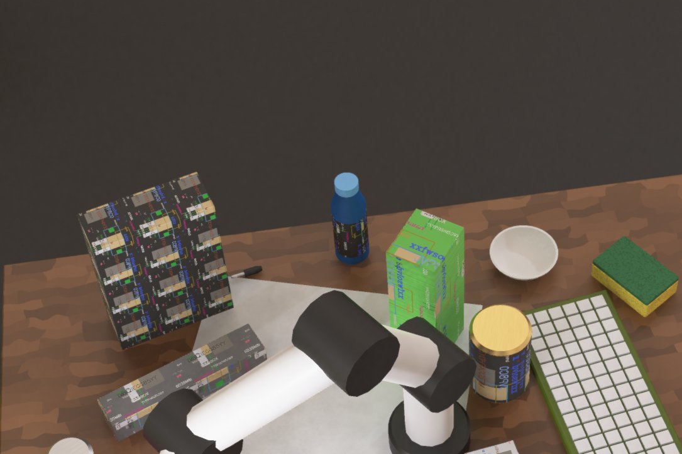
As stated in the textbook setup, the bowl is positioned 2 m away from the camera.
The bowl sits 2 m from the camera.
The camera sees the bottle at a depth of 1.93 m.
